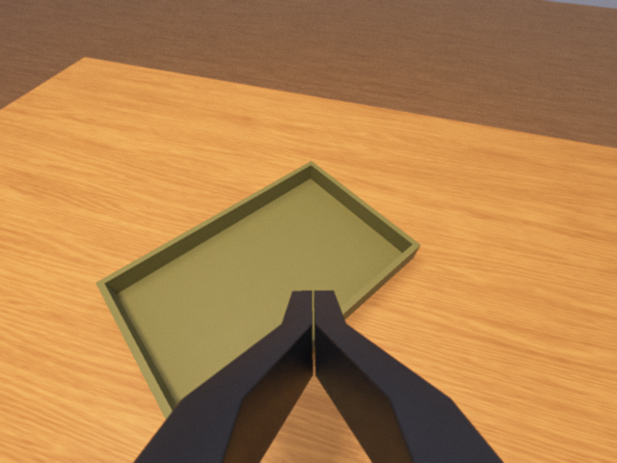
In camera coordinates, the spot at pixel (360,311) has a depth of 320mm.
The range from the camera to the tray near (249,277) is 337mm.
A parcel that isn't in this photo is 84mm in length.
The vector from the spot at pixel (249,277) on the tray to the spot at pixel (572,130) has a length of 2435mm.
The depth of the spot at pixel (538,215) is 406mm.
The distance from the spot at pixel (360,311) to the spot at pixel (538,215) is 286mm.
